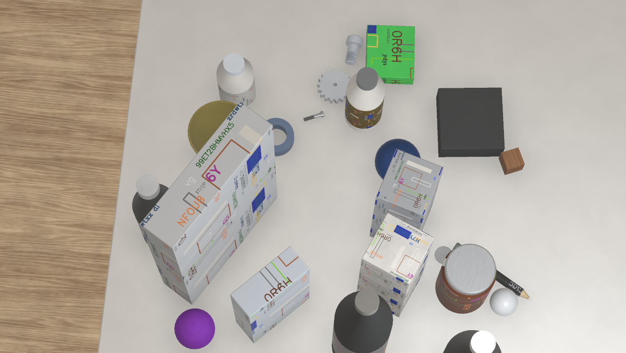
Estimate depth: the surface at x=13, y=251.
2.96 m

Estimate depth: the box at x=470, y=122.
2.16 m

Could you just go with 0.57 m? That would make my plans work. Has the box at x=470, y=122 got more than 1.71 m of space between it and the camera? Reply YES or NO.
YES

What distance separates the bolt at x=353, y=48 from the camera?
2.21 m

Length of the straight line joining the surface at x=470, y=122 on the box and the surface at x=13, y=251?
1.17 m

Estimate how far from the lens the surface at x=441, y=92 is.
2.17 m

